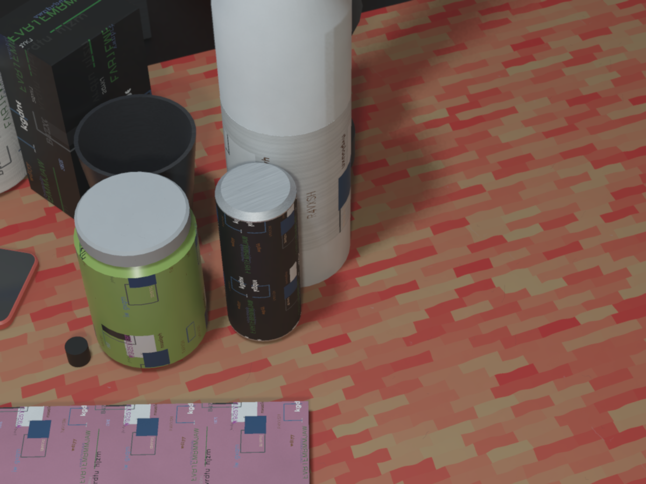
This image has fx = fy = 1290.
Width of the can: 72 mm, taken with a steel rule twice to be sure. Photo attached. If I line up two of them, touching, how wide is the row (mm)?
144 mm.
